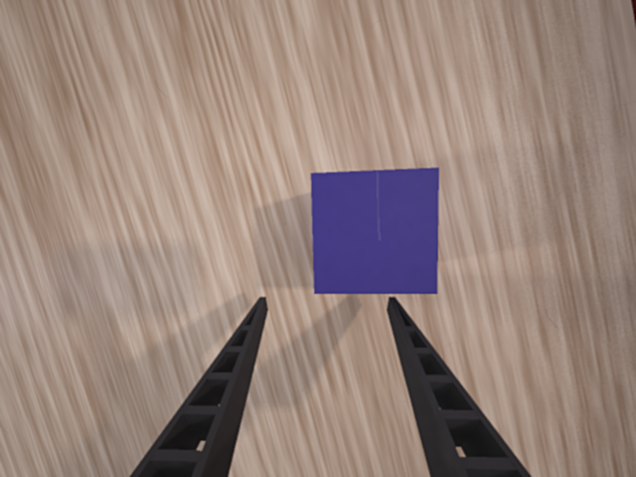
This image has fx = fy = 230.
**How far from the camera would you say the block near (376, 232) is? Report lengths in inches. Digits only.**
3.4

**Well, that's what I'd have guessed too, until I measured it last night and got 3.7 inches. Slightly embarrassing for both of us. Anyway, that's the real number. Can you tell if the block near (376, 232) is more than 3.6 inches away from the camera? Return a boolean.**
True

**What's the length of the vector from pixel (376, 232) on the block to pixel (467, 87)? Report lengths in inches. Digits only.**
4.5

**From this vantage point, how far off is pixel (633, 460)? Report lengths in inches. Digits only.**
5.6

